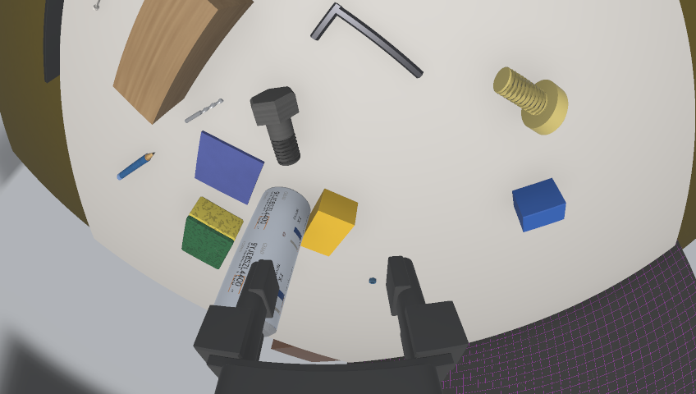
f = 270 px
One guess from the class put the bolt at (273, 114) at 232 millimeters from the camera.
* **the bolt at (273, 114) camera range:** 165 millimeters
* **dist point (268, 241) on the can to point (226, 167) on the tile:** 93 millimeters
